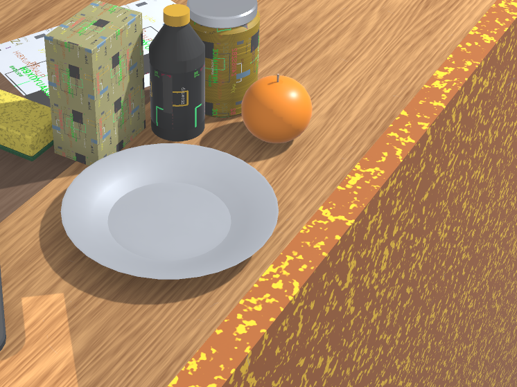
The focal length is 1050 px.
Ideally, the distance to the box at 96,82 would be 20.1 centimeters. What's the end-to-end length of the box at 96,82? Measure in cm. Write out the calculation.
Depth ≈ 118.6 cm
Edge pixels: (92, 2), (97, 160)
Size in pixels = √((97 − 92)² + (160 − 2)²) = 158 px
Physical size = depth × size in pixels ÷ focal length = 118.6 × 158 ÷ 1050 = 17.8 cm
